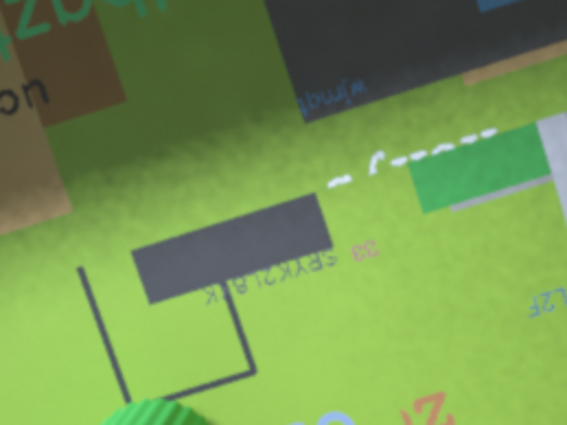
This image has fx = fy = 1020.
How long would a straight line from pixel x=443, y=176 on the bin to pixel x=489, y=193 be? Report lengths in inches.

0.4

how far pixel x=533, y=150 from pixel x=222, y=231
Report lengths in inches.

2.4

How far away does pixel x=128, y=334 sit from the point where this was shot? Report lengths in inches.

7.9

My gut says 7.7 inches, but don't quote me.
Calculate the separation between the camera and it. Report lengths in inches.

7.9

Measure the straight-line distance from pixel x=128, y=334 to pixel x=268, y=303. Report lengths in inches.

1.1

